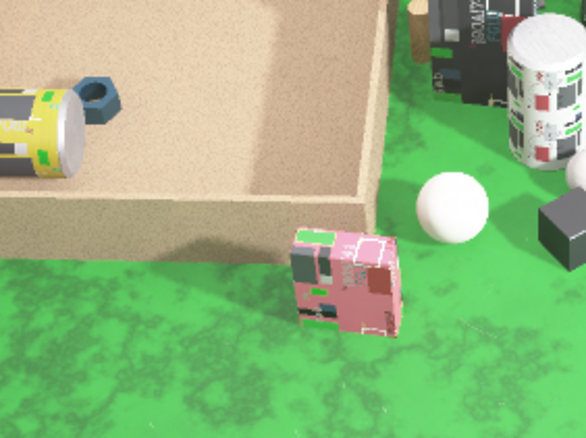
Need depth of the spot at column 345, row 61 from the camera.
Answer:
Around 5.2 ft.
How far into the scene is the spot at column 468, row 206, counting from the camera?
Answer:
I'd estimate 4.6 ft.
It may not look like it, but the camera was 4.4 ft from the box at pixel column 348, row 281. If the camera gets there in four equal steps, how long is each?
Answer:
That comes to 1.1 ft.
